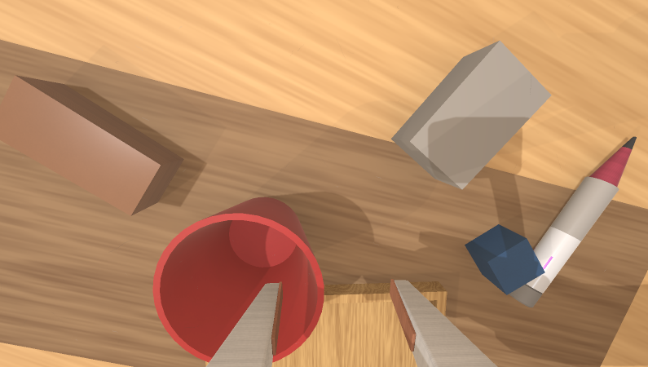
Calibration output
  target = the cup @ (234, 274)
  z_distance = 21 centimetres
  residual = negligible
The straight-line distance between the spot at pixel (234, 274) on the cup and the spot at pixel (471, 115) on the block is 18.7 centimetres.
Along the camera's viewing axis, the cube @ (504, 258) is 21.1 centimetres out.
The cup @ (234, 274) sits 21 centimetres from the camera.
